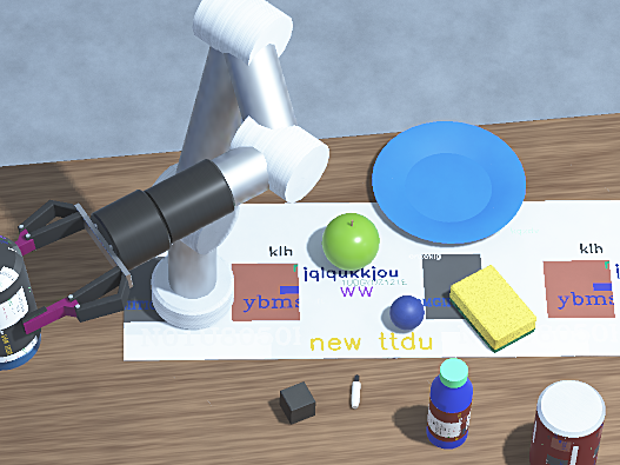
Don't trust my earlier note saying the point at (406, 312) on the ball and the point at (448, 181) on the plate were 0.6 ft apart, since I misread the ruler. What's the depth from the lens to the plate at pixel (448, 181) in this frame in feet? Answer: 11.9 ft.
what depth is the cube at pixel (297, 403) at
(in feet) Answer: 11.2 ft.
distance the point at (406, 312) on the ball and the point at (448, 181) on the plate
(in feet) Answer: 0.7 ft.
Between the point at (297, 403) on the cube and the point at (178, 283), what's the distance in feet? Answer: 0.6 ft.
